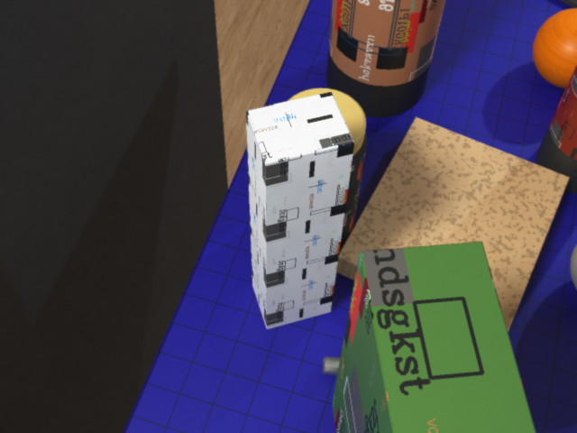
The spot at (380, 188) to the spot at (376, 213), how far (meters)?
approx. 0.024 m
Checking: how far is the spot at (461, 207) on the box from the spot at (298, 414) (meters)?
approx. 0.201 m
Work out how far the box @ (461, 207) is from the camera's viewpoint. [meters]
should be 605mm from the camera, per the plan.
approx. 0.61 m
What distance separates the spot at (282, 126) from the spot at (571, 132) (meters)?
approx. 0.28 m
